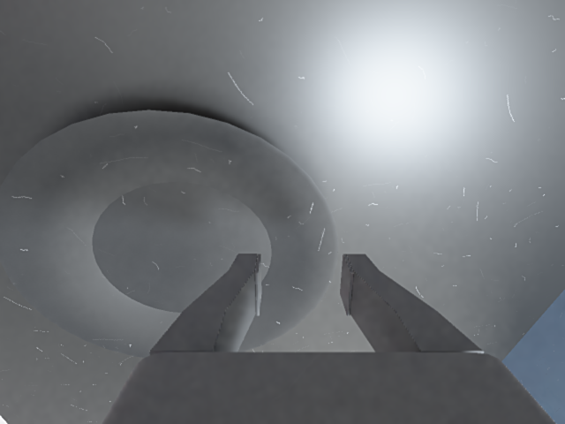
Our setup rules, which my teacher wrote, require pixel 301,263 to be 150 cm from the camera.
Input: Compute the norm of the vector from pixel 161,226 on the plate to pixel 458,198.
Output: 19.8 cm
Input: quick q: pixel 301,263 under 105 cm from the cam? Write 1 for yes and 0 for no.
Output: 1
